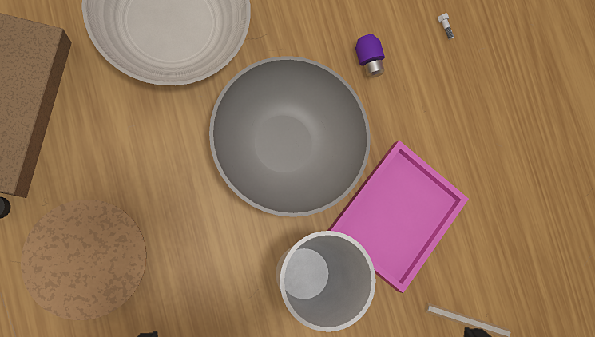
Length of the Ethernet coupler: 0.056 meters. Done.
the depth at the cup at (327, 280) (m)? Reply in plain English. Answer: Its depth is about 0.441 meters.
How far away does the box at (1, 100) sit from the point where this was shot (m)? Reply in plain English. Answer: Roughly 0.383 meters.
